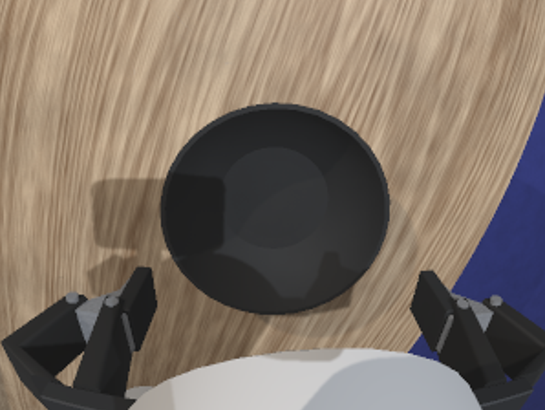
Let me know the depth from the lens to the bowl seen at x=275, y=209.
Approx. 23.3cm
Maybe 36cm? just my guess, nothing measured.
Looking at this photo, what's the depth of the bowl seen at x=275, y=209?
Approx. 23.3cm
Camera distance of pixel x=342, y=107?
Approx. 21.3cm
